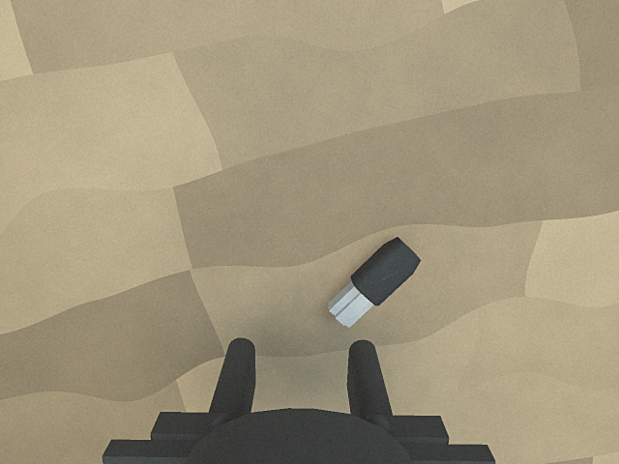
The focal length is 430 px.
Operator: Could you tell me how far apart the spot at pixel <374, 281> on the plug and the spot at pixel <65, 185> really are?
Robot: 4.9 in
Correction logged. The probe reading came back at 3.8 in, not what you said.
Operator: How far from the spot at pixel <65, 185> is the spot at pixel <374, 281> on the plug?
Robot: 3.8 in
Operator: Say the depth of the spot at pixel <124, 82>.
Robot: 4.8 in
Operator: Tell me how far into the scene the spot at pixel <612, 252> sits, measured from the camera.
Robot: 5.6 in
